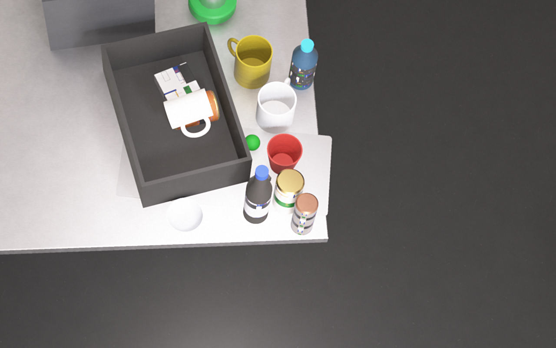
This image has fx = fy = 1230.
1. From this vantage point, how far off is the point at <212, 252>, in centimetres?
351 centimeters.
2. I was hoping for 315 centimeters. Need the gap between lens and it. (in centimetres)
351 centimeters.
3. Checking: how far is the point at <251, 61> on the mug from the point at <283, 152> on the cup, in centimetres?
26 centimeters.
